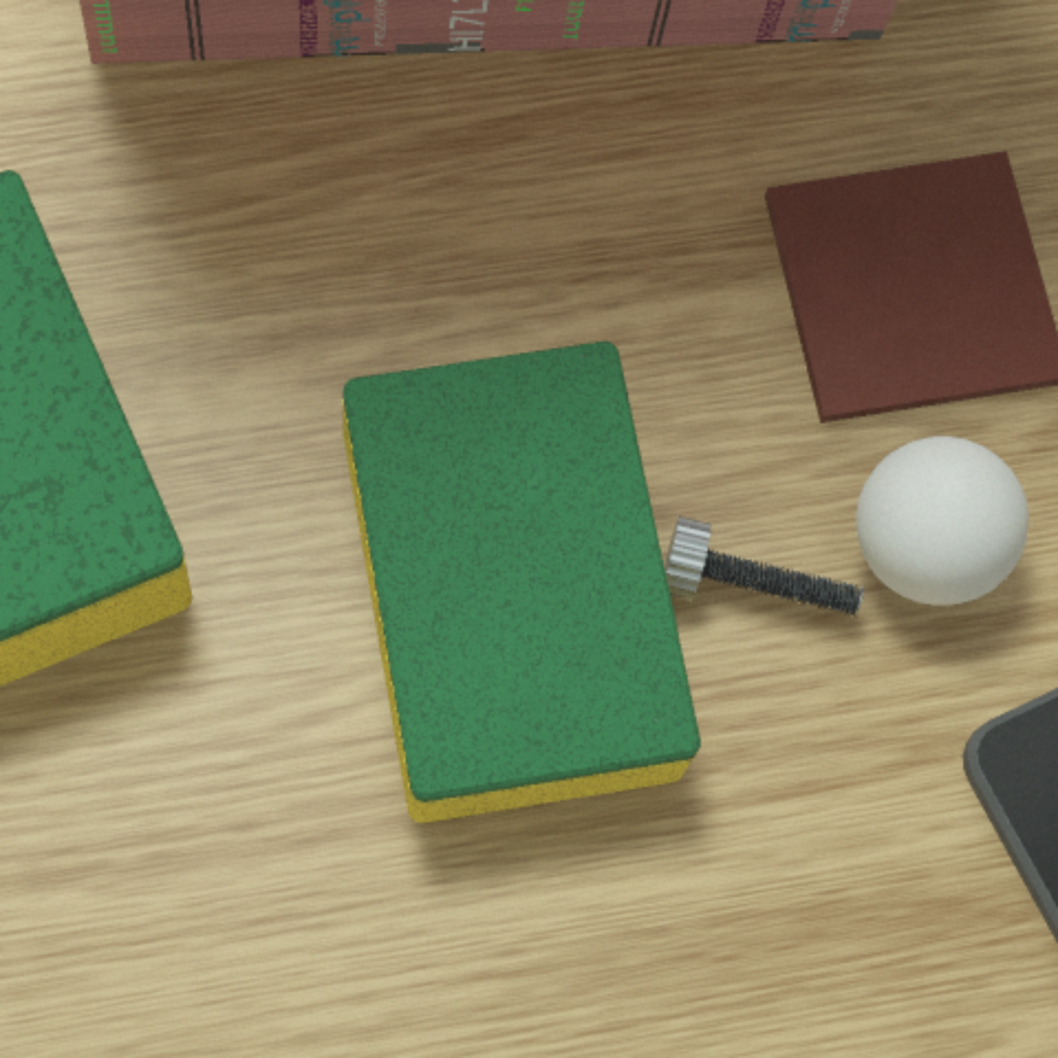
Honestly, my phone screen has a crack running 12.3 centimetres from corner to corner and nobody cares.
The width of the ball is 3.9 centimetres.
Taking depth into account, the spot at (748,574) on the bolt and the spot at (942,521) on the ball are 4.8 centimetres apart.
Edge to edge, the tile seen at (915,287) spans 6.4 centimetres.
